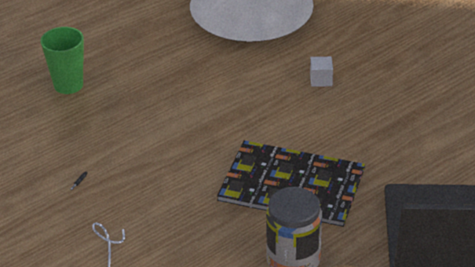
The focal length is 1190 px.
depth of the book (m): 1.9
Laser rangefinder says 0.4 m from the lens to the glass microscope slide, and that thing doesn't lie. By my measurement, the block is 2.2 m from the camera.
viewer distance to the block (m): 2.2
